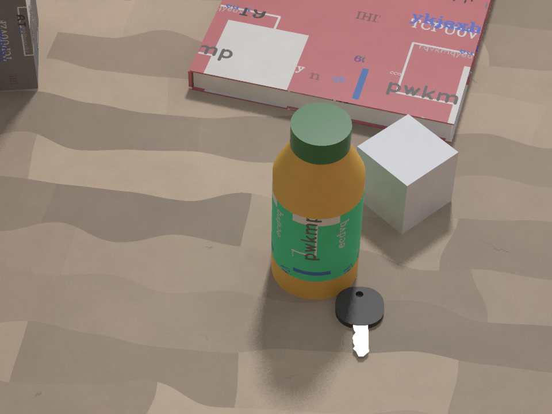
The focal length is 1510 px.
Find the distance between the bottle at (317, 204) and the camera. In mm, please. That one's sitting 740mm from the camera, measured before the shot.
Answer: 740
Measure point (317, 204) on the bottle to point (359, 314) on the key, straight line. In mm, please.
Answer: 76
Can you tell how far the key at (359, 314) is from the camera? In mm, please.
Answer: 784
